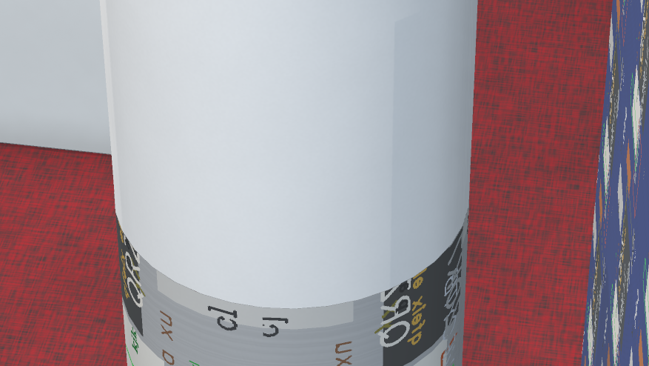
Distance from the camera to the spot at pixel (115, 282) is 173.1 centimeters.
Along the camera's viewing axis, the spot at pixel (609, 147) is 55.6 centimeters out.
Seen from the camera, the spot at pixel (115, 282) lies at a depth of 173.1 centimeters.
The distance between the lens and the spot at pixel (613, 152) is 54.3 centimeters.
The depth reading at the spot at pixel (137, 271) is 58.5 centimeters.
